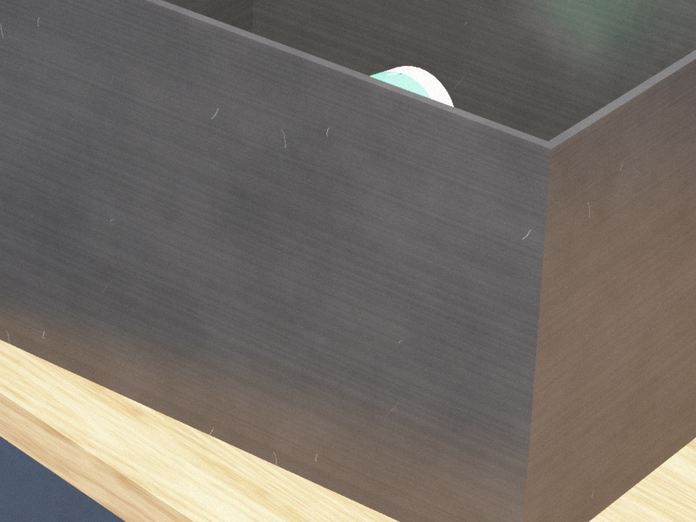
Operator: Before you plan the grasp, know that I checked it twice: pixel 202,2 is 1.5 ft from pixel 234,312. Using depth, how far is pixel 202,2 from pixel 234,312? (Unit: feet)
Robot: I get 1.5 ft.
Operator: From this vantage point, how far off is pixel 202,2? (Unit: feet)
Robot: The camera is 7.8 ft from pixel 202,2.
